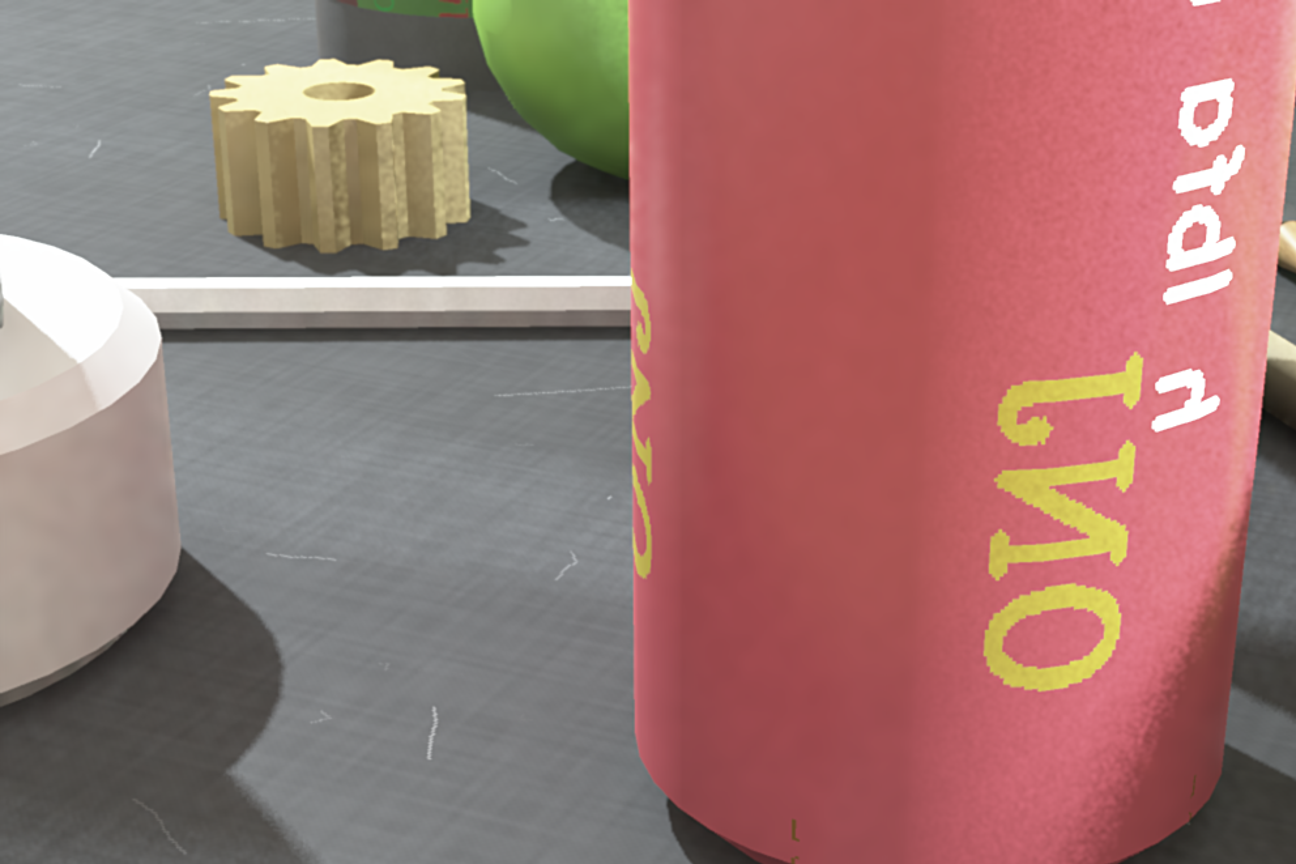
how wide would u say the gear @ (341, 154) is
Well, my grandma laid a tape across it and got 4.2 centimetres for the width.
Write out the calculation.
True size ≈ 4.2 cm (from the question)
There's nothing to calculate: the width is 4.2 cm.
